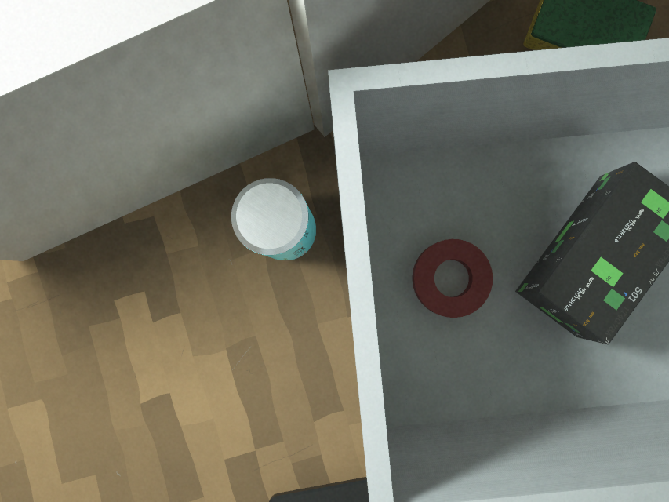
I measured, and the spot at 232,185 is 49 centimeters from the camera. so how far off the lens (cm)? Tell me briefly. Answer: Measured from the camera, the spot at 232,185 is 49 centimeters away.
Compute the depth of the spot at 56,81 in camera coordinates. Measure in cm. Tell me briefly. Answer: The spot at 56,81 is at a depth of 24.8 centimeters.
